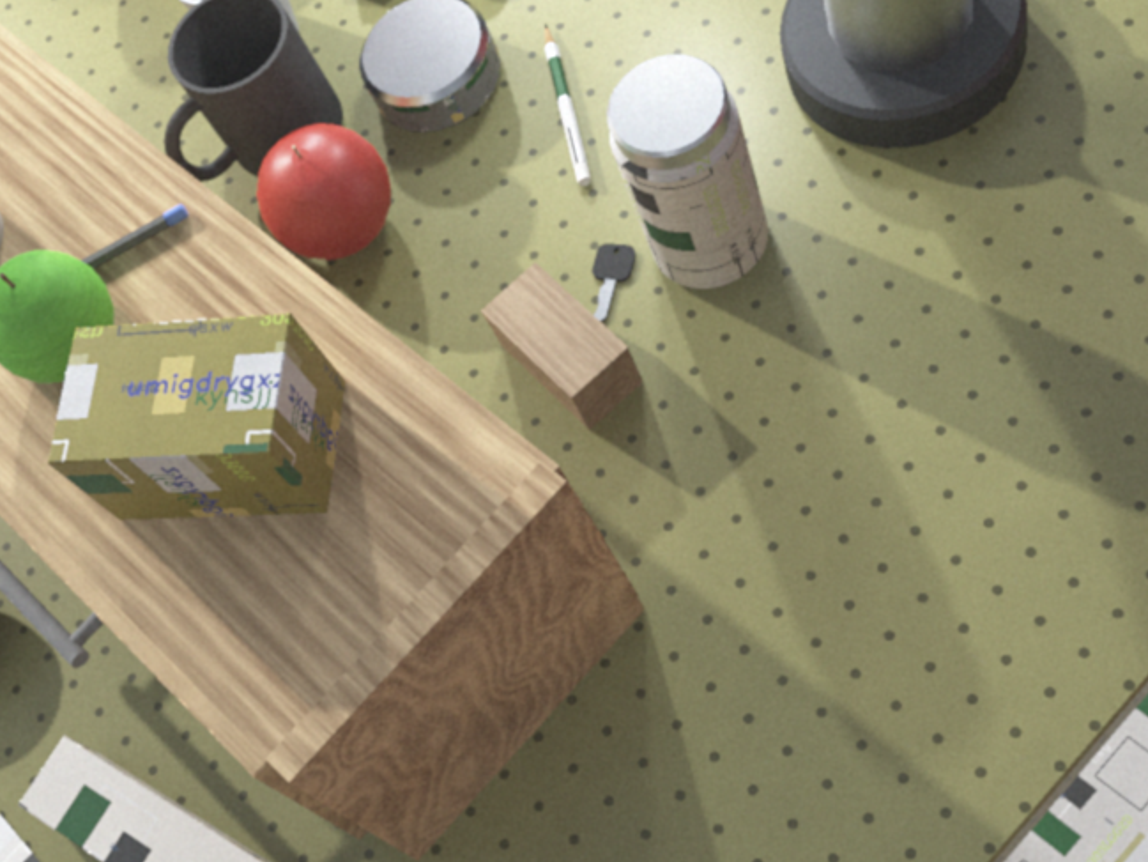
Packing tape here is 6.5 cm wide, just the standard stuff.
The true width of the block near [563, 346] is 4.7 cm.
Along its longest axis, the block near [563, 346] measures 9 cm.
